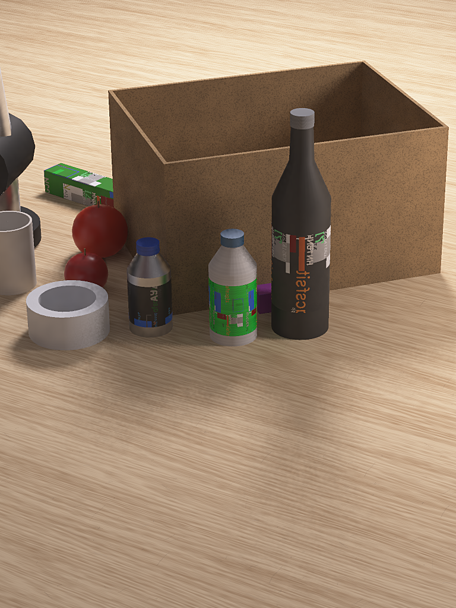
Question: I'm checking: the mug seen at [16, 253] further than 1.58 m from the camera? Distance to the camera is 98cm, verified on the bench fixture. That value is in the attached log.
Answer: No.

